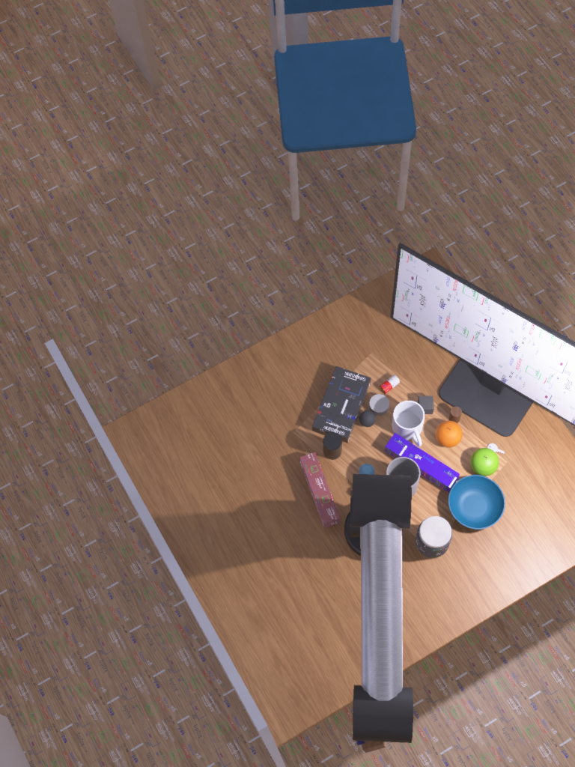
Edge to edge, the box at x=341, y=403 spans 0.3 ft.
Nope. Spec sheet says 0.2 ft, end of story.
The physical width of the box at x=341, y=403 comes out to 0.2 ft.
